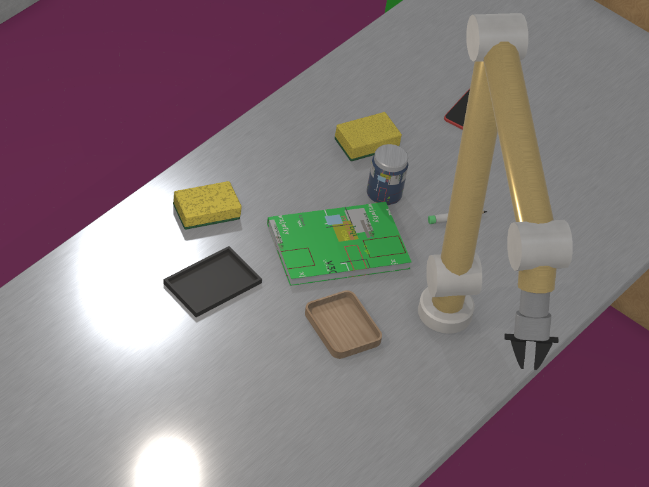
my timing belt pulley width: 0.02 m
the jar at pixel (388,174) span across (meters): 0.07
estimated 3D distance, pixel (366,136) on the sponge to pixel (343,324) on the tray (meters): 0.47
